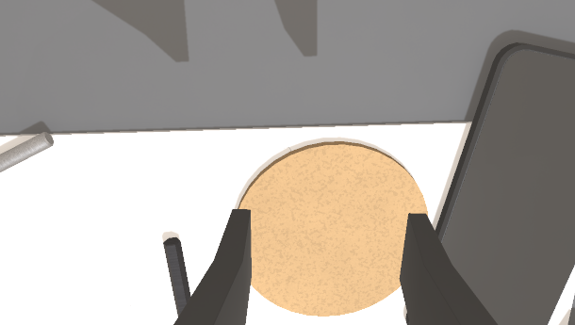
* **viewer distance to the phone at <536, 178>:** 0.243 meters.
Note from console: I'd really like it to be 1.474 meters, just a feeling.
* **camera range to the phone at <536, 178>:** 0.243 meters.
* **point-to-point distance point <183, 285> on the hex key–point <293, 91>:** 0.102 meters.
